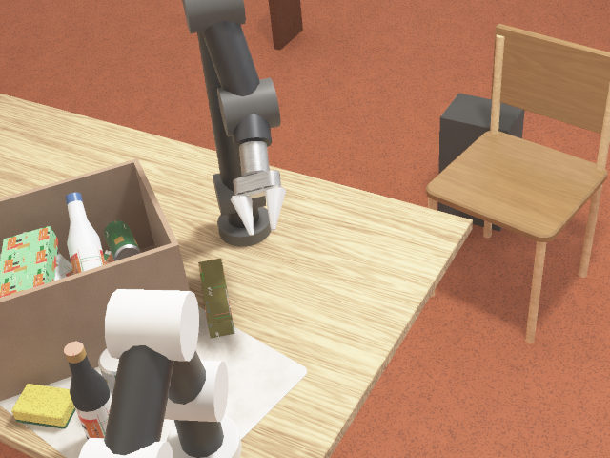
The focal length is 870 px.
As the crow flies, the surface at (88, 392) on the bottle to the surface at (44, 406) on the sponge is 0.19 metres.
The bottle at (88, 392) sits 1.37 metres from the camera.
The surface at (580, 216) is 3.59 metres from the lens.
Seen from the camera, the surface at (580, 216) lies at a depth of 3.59 metres.
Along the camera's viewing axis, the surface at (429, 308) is 3.25 metres out.
